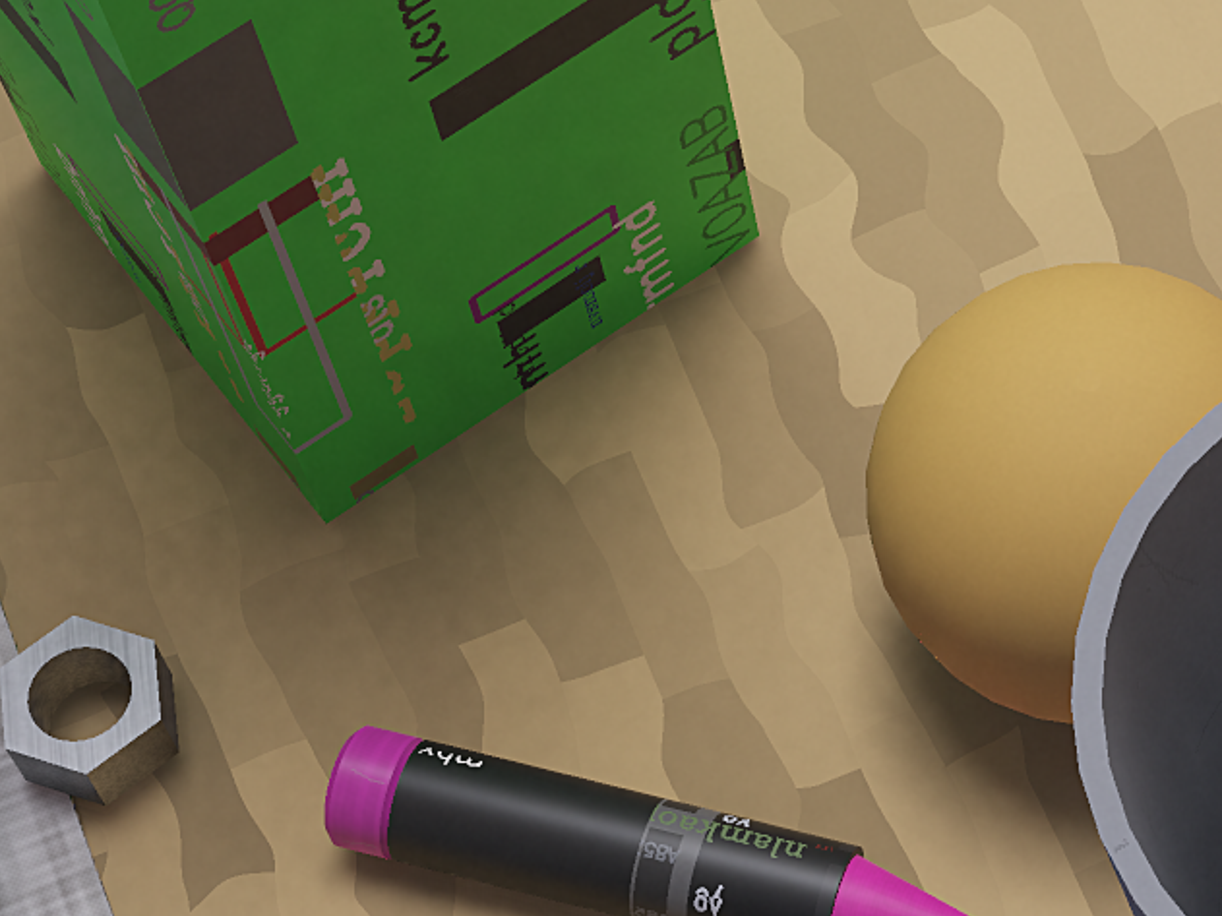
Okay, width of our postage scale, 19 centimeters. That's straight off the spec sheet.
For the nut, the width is 2.2 centimeters.
